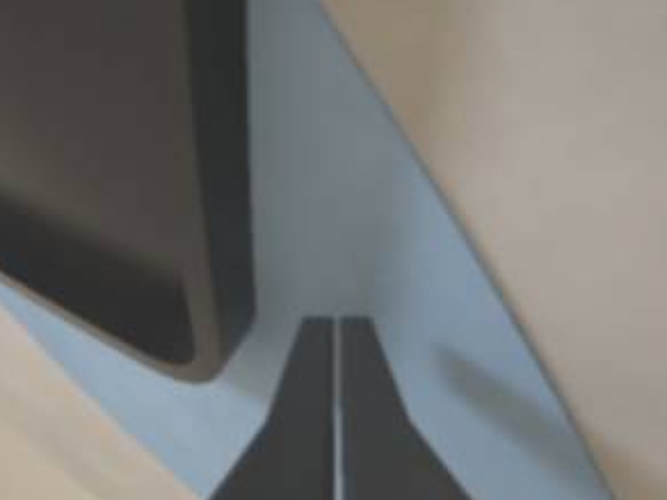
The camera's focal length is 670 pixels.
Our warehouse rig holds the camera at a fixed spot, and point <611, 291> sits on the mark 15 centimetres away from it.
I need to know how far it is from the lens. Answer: 15 centimetres.
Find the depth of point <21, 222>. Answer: Roughly 26 centimetres.
